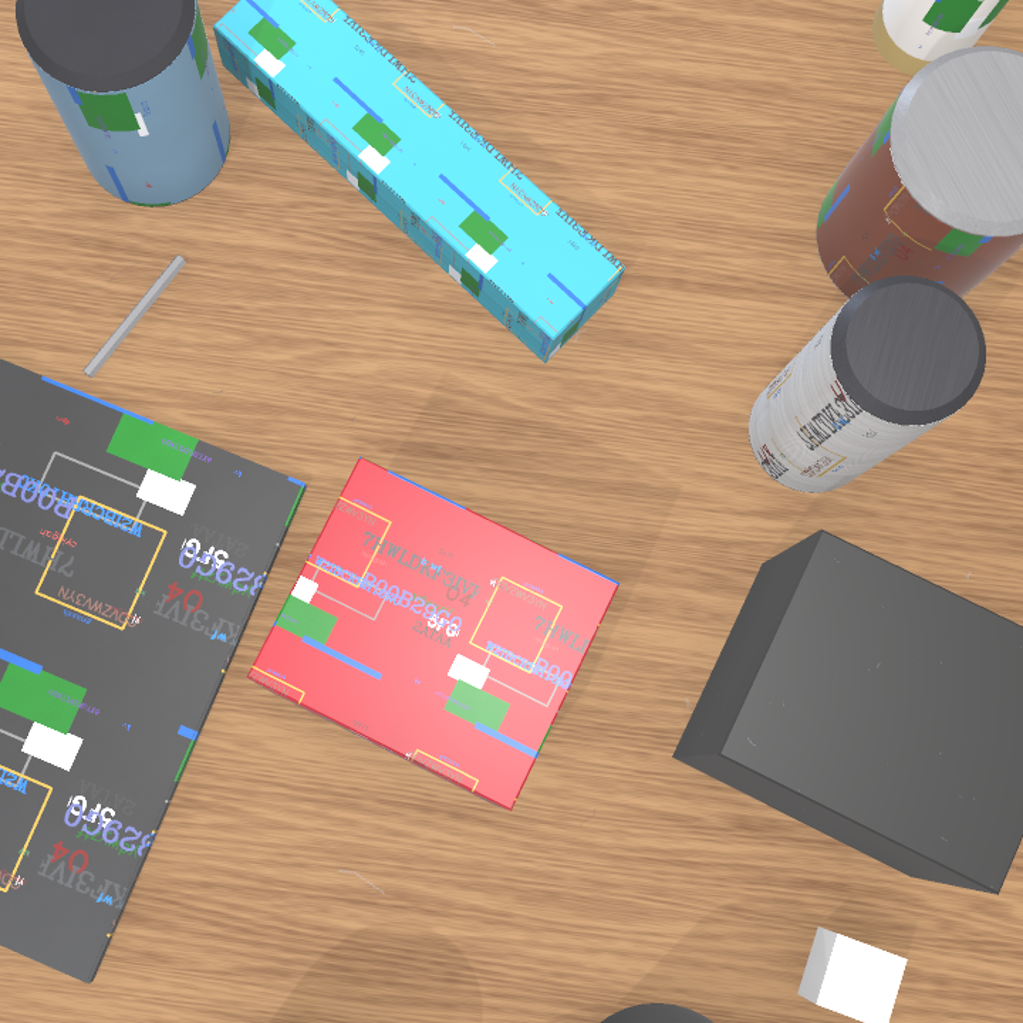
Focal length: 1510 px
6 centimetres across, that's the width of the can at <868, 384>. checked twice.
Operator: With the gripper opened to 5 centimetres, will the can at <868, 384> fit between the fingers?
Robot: nope
